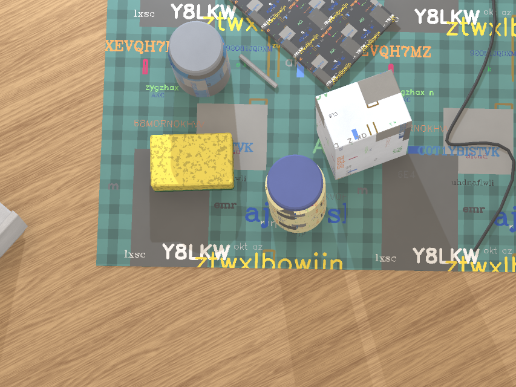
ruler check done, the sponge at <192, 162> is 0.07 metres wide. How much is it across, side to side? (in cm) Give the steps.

Actual size = 7.0 cm (as stated)
So the width is 7.0 cm.
